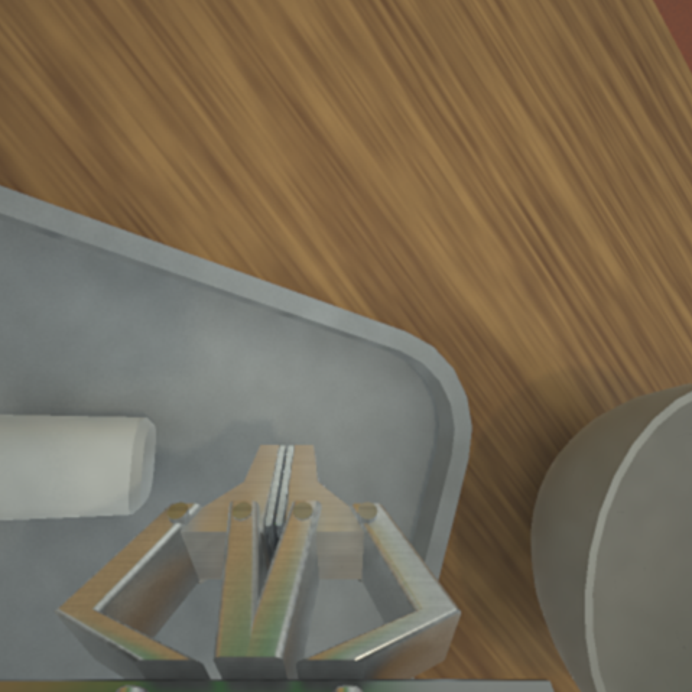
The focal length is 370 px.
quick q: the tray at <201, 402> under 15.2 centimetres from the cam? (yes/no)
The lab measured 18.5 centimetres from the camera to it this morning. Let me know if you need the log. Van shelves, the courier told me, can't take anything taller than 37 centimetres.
no
